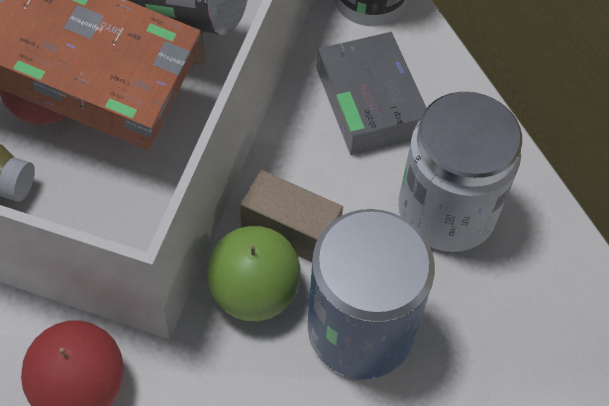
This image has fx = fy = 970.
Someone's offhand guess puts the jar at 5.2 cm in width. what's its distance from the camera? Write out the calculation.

True size: about 7.0 cm
Edges: (407, 158), (511, 184)
Apparent size = sqrt((511 - 407)^2 + (184 - 158)^2) = 107 px
Depth = focal length * true size / apparent size = 970 * 7.0 / 107 = 63.5 cm
